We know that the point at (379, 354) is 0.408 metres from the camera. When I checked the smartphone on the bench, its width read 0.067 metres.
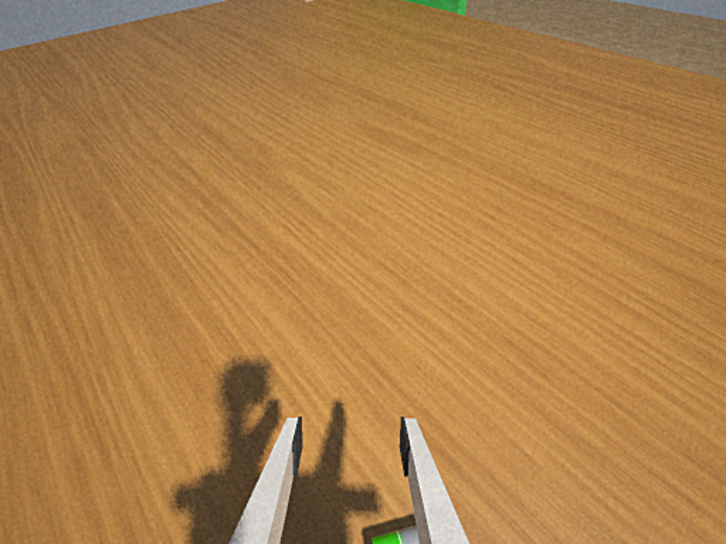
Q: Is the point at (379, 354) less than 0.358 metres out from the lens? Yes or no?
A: no
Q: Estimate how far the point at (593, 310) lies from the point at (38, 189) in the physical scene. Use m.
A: 0.864
